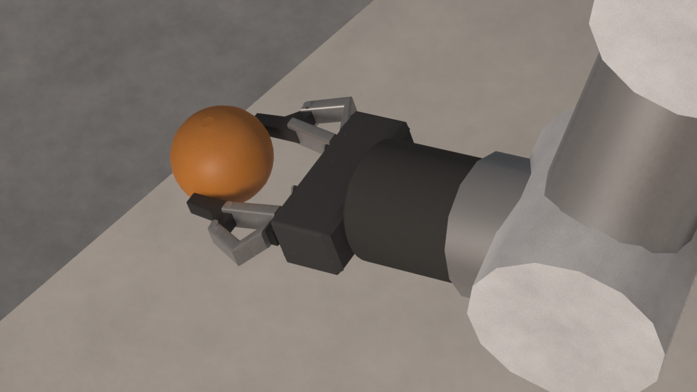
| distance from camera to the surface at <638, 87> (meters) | 1.37 |
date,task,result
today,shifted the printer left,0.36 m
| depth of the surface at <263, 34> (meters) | 3.43 |
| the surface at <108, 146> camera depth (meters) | 3.33 |
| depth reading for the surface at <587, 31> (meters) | 2.07 |
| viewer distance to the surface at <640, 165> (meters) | 1.4 |
